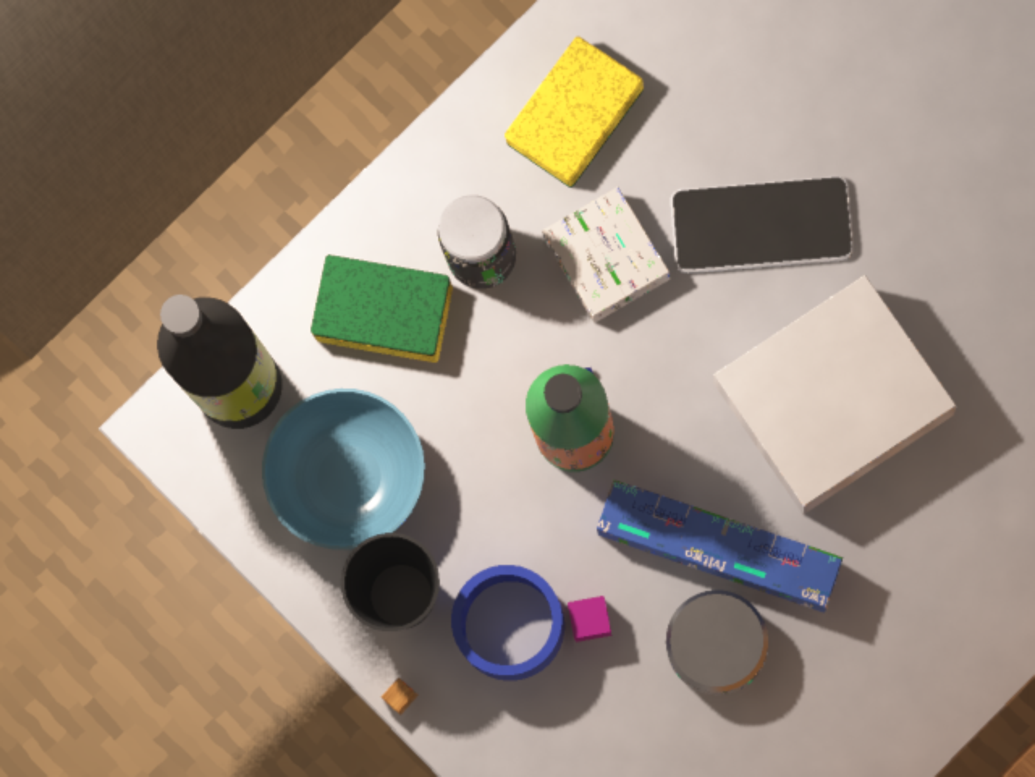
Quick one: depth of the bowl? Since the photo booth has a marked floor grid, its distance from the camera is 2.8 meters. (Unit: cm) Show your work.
Distance from the camera = 280.0 cm (your figure)
No estimate is needed, so the answer is 280.0 cm.
